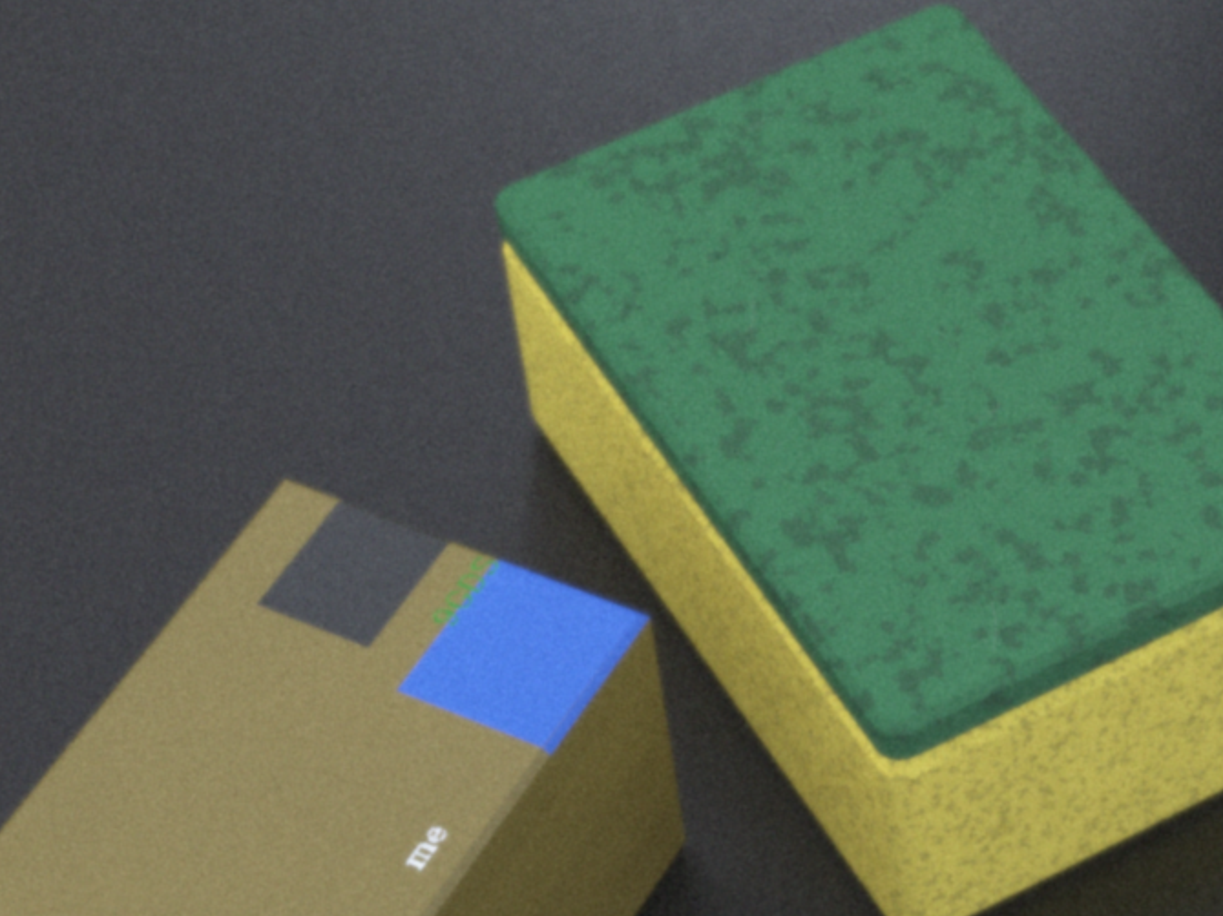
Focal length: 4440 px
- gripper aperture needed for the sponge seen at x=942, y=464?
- Probably around 6.7 centimetres.
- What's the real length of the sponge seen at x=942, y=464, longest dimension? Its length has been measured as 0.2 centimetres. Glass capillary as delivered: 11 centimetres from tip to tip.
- It looks closer to 9.6 centimetres, so I'd double-check that 0.2 centimetres.
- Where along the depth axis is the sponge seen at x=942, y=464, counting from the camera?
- Roughly 45.6 centimetres.
